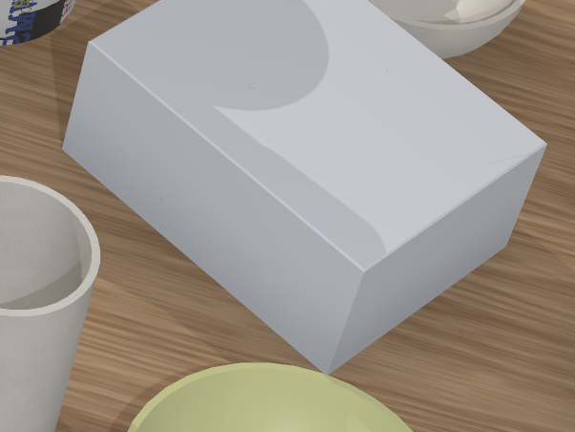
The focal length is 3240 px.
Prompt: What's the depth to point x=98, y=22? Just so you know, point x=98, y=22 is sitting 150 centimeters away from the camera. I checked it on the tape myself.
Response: It's 150 centimeters away.

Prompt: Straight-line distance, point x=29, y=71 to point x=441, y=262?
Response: Straight line: 21 centimeters.

